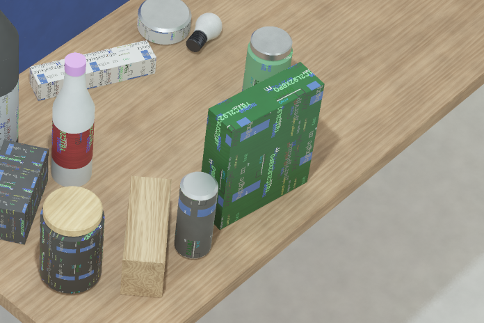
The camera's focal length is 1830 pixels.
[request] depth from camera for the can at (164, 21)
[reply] roughly 9.4 feet
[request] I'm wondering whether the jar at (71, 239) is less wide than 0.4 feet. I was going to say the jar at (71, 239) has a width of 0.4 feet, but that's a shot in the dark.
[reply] yes
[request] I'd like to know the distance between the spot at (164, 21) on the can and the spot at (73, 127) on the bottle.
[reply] roughly 1.2 feet
